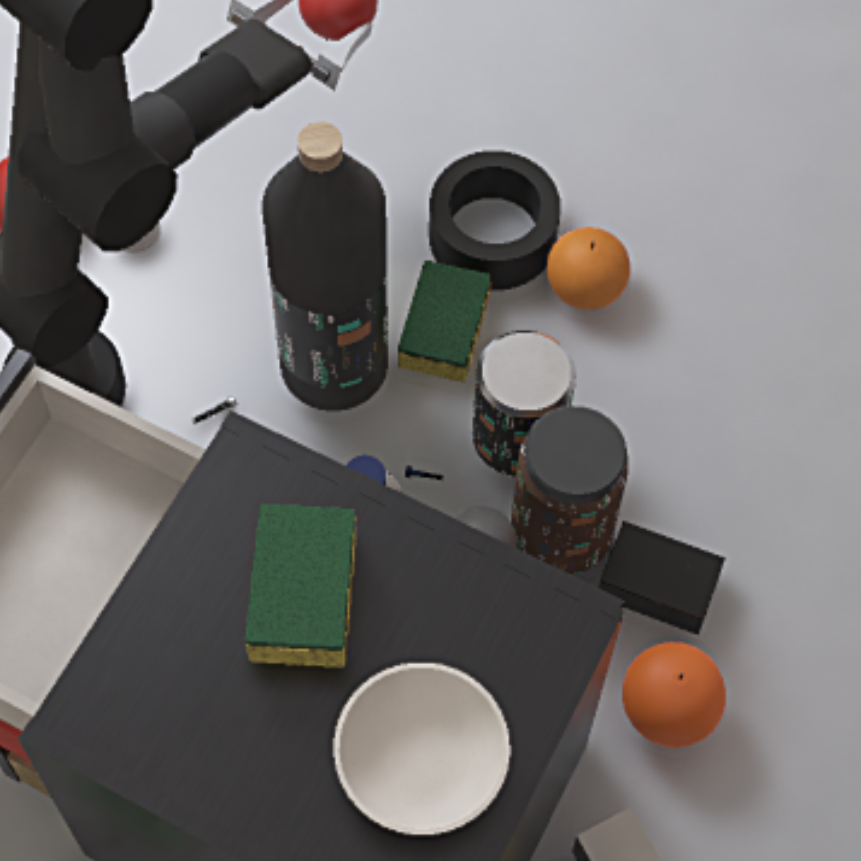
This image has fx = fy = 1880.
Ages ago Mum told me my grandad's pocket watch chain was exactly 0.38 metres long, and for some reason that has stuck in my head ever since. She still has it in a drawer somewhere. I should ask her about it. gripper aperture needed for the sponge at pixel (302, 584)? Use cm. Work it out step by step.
Depth: about 111.0 cm
Edge pixels: (252, 581), (351, 589)
Size in the image = sqrt((351 - 252)^2 + (589 - 581)^2) = 99 px
True size = depth * size in the image / focal length = 111.0 * 99 / 1880 = 5.8 cm
